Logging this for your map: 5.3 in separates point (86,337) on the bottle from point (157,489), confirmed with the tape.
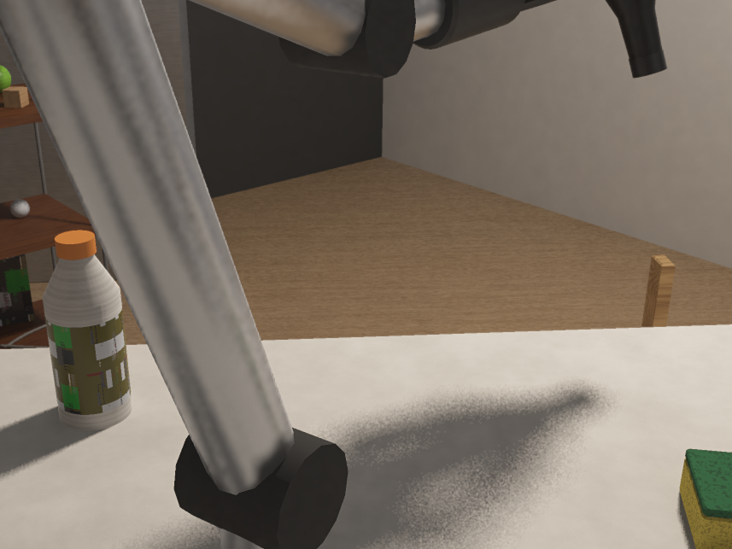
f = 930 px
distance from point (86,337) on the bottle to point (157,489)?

5.3 in

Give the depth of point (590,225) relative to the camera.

140.8 in

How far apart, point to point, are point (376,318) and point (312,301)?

9.2 in

